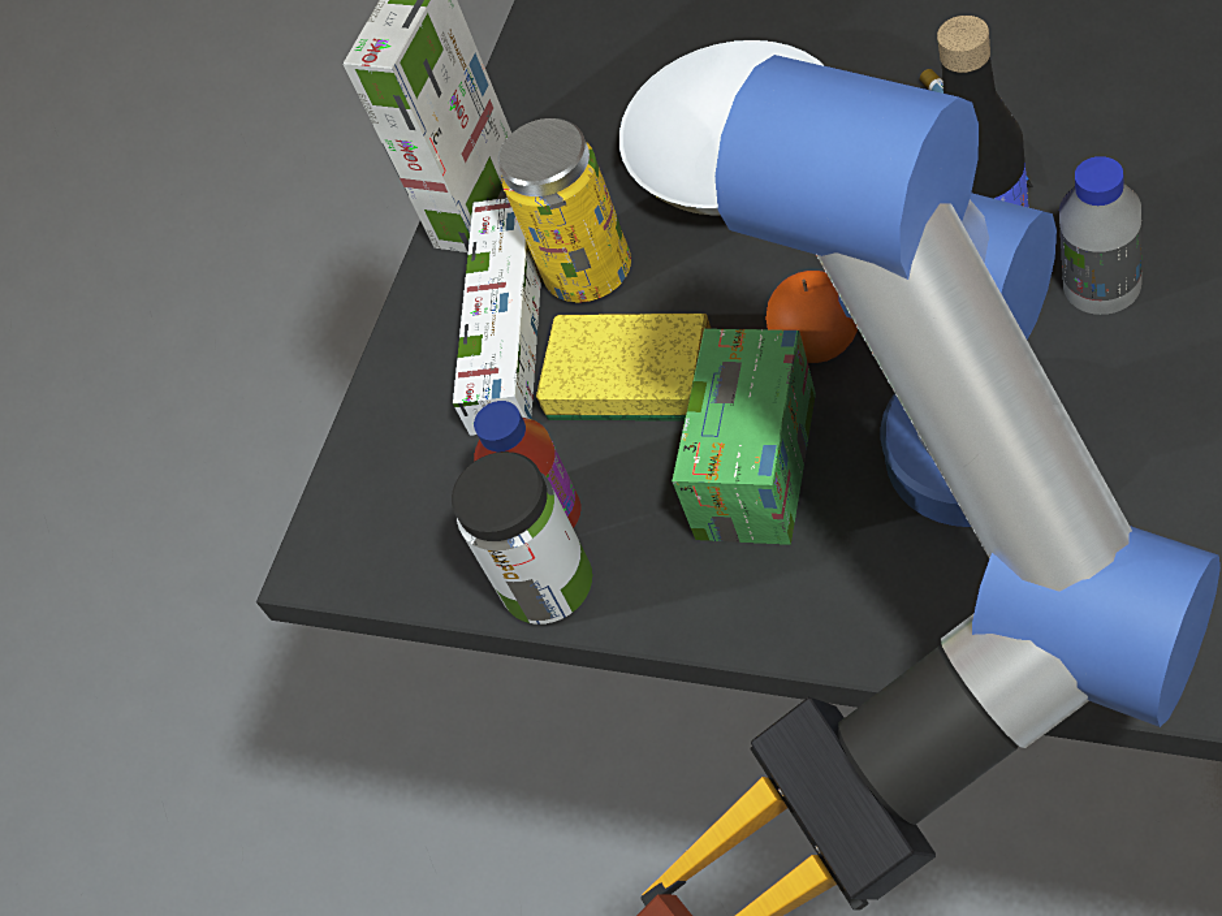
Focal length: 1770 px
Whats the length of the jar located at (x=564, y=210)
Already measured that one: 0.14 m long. 0.14 m
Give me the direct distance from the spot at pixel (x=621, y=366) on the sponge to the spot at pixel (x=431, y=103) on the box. approximately 0.23 m
